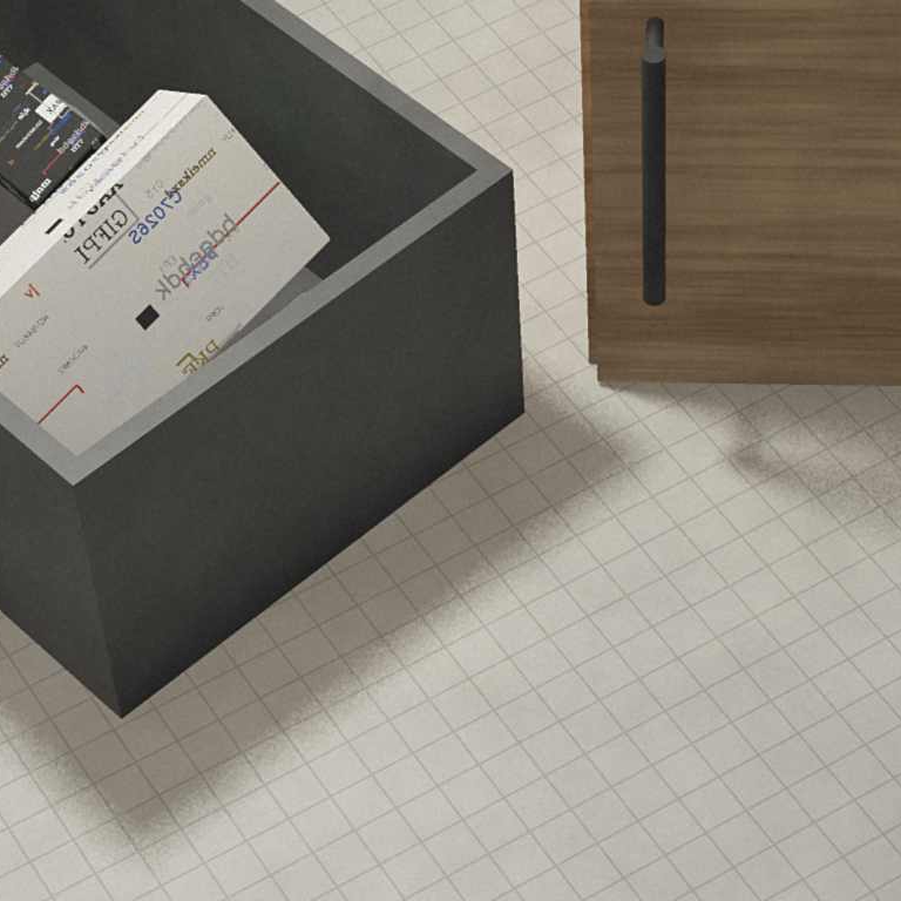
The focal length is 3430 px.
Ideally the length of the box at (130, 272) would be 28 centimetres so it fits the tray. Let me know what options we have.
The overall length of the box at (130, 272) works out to 16 centimetres.
